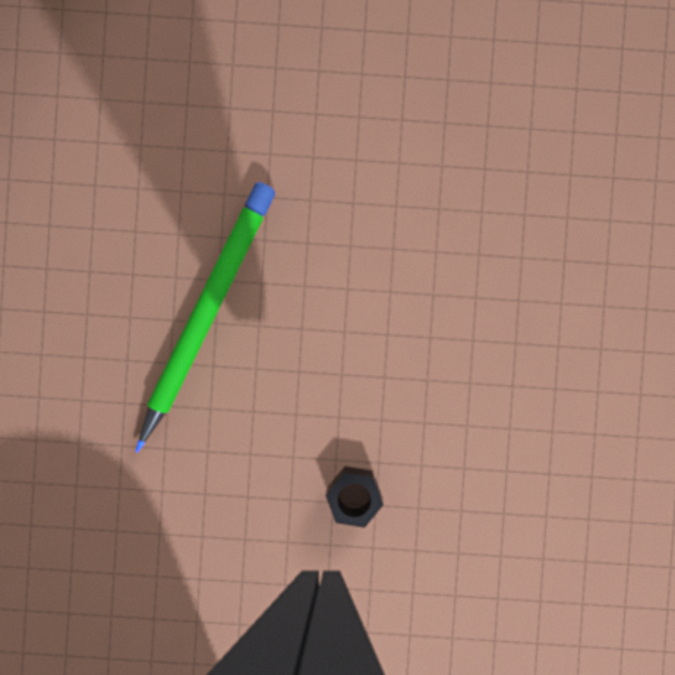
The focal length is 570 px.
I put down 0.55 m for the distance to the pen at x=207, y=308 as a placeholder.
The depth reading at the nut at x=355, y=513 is 0.182 m.
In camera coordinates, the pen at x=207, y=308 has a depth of 0.179 m.
